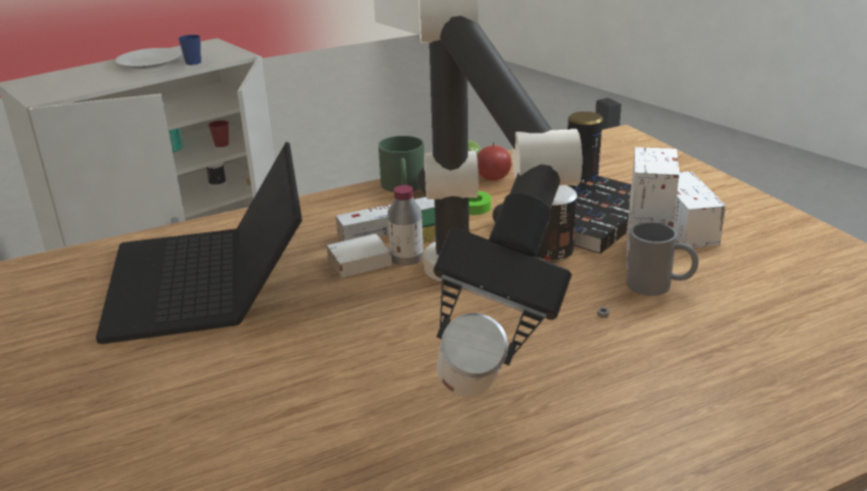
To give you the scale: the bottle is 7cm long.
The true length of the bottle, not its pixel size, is 7cm.
